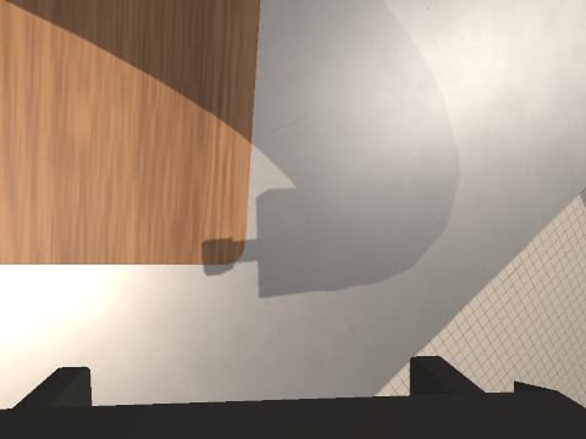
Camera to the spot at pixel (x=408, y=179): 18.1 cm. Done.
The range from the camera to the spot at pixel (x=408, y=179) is 18.1 cm.
